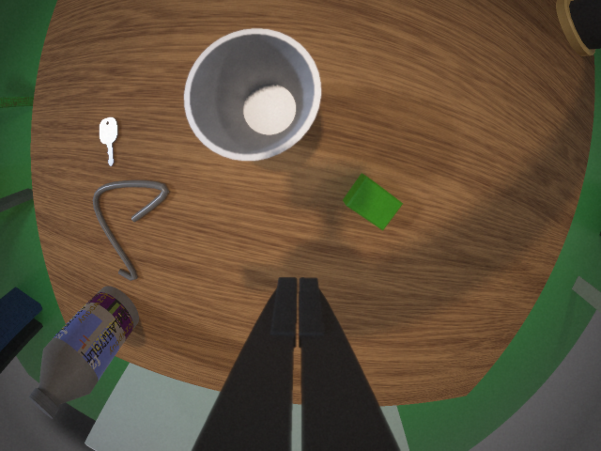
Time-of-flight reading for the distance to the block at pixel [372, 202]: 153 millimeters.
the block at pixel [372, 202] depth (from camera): 153 millimeters
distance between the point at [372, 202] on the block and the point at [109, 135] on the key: 201 millimeters
